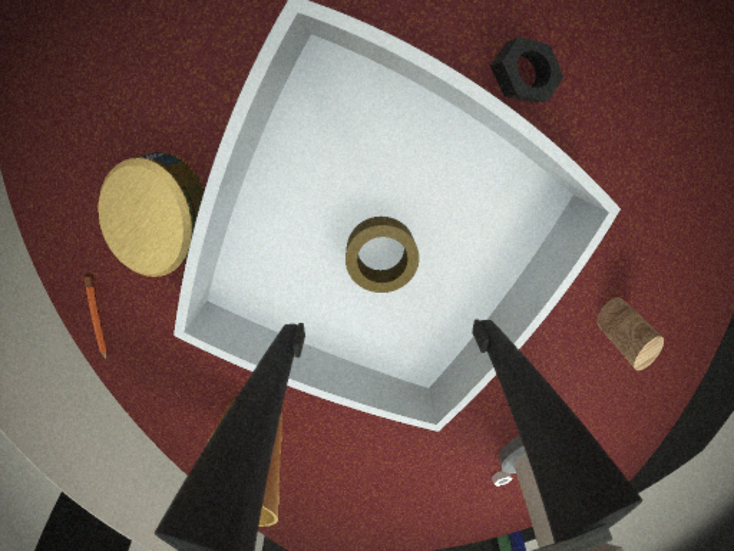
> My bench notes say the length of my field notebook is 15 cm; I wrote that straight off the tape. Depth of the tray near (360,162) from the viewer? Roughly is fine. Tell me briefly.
Along the camera's viewing axis, the tray near (360,162) is 19 cm out.
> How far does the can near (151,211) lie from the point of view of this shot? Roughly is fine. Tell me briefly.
The can near (151,211) is at a depth of 17 cm.
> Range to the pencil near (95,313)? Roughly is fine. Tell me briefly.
The distance between the lens and the pencil near (95,313) is 24 cm.
